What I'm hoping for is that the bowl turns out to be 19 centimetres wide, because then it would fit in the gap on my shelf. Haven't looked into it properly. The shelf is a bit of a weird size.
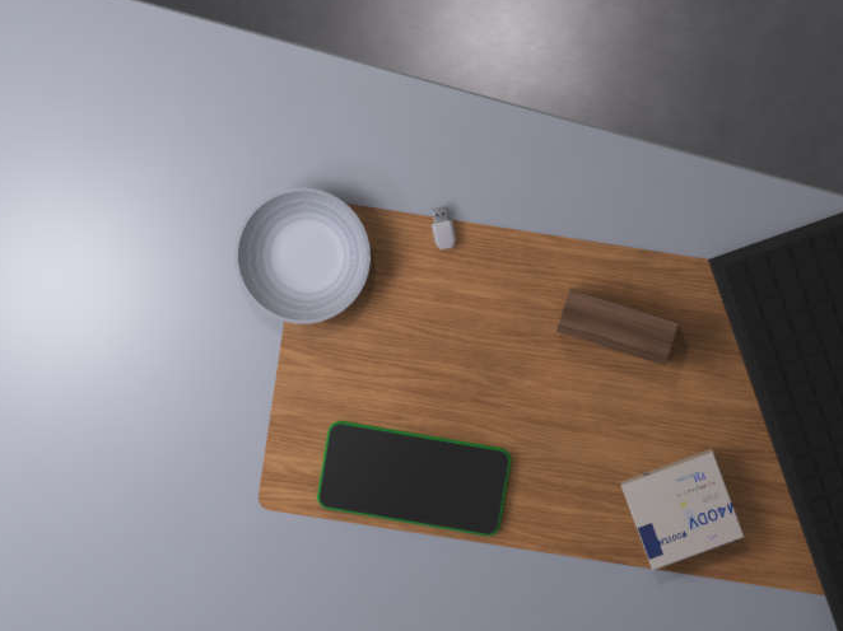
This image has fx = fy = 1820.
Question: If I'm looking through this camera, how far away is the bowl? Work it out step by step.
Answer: Actual size ≈ 11.0 cm
Edge pixels: (234, 256), (369, 256)
Size in pixels = 369 - 234 = 135 px
Distance = focal length × actual size / size in pixels = 1820 × 11.0 / 135 = 148.3 cm
